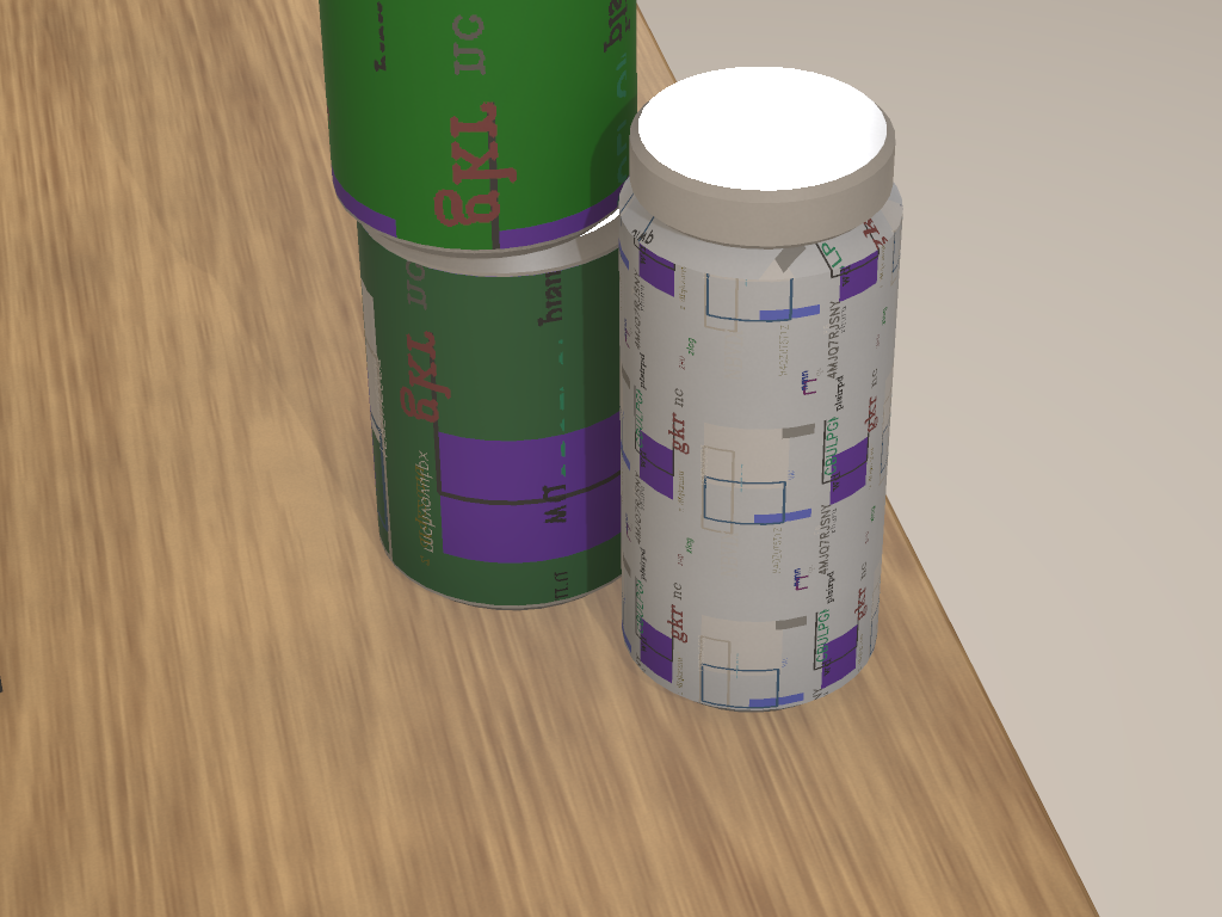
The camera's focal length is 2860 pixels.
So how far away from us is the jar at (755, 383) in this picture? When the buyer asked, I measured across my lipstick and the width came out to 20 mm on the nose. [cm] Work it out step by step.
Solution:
Real span ≈ 6.3 cm
Endpoints: (621, 389), (892, 389)
Span in the image = 892 - 621 = 271 px
Depth = focal length · real span / span in the image = 2860 · 6.3 / 271 = 66.5 cm
